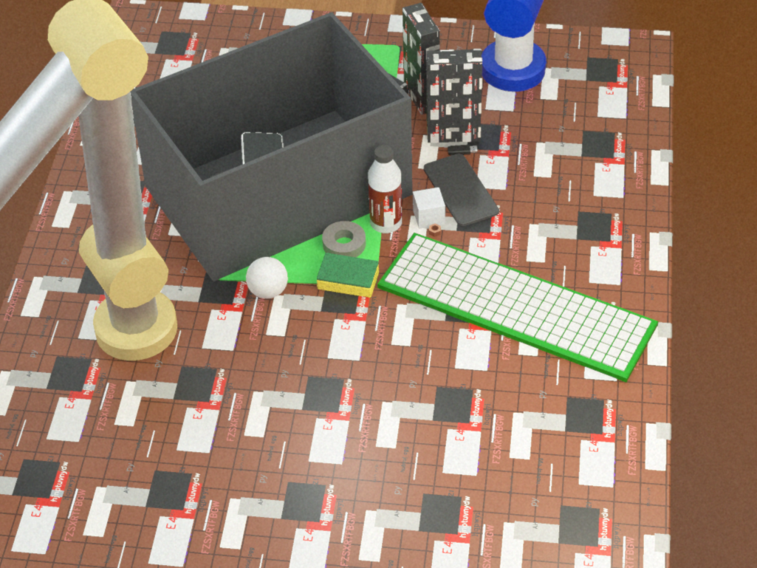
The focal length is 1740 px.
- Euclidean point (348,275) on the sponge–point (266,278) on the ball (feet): 0.4
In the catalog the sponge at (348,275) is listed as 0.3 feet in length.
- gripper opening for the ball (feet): 0.2
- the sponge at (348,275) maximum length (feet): 0.3
